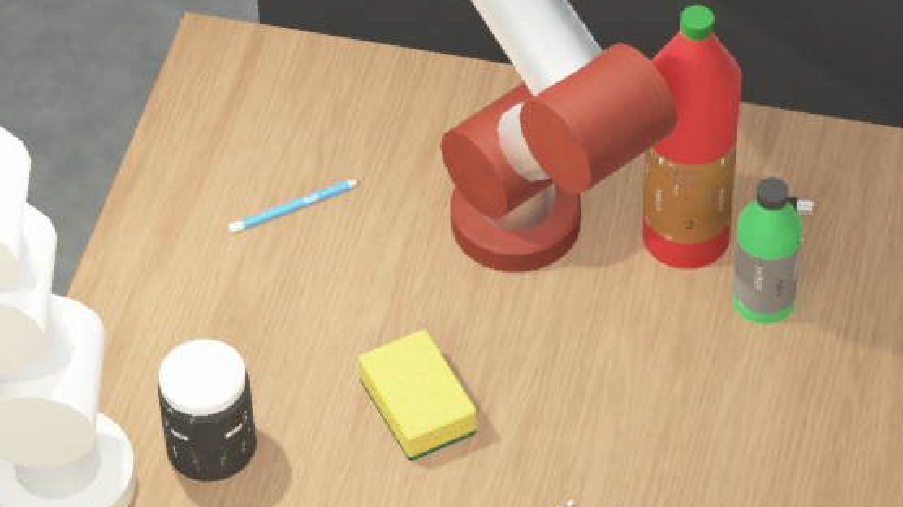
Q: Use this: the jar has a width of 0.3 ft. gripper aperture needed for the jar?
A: For the jar, the width is 0.3 ft.
